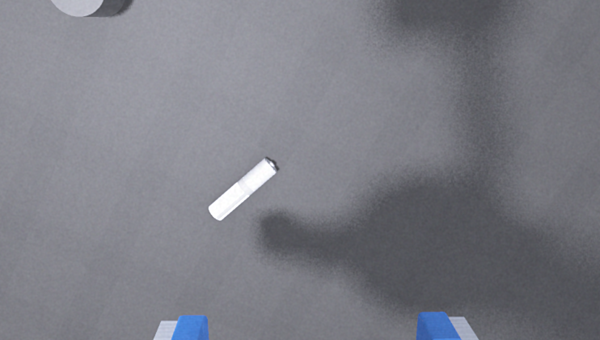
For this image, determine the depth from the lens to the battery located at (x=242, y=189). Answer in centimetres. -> 26.6 cm
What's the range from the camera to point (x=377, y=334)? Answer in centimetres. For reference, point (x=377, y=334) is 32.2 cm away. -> 32.2 cm
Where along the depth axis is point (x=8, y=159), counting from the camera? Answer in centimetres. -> 27.2 cm
